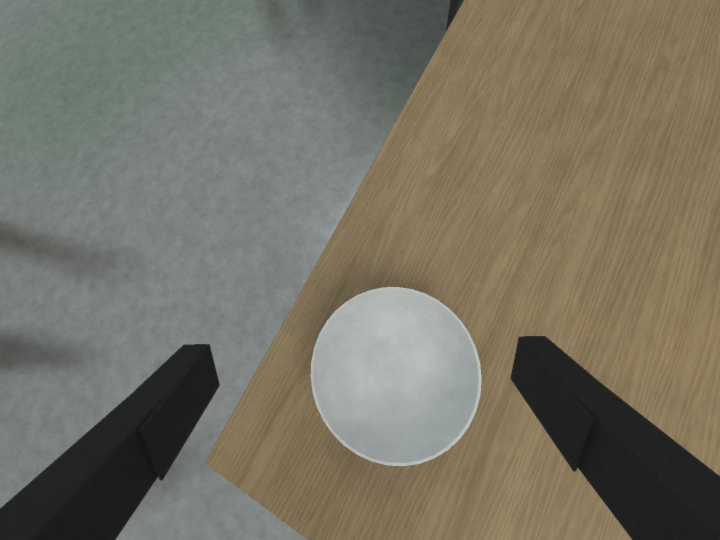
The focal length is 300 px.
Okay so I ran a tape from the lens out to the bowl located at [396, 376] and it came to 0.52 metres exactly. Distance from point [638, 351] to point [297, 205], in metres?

1.984

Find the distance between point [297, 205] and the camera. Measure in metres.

2.142

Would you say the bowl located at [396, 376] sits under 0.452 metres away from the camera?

No

